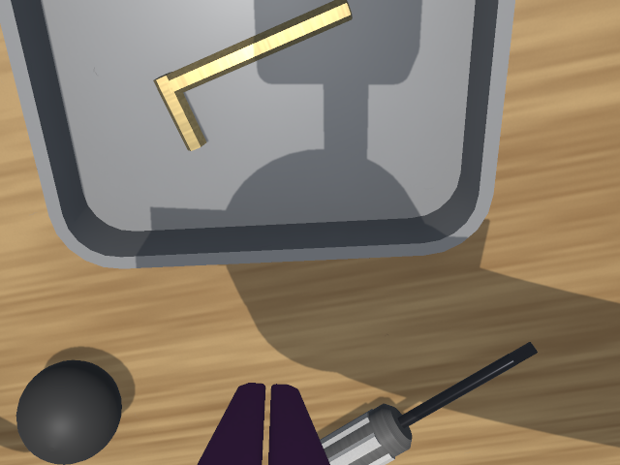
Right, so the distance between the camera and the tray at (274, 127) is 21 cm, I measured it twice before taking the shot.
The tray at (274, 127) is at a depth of 21 cm.
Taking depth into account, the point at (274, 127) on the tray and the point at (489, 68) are 7.6 cm apart.
